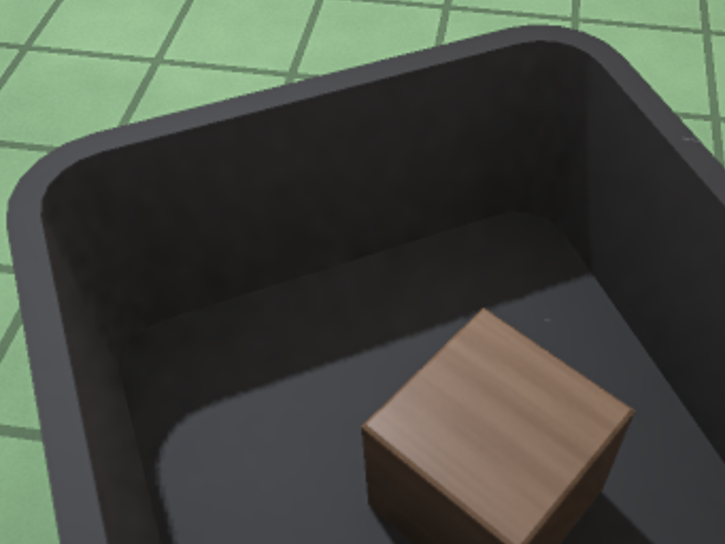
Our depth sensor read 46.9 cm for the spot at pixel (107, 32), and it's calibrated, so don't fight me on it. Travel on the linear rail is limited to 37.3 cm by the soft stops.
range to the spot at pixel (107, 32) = 46.9 cm.
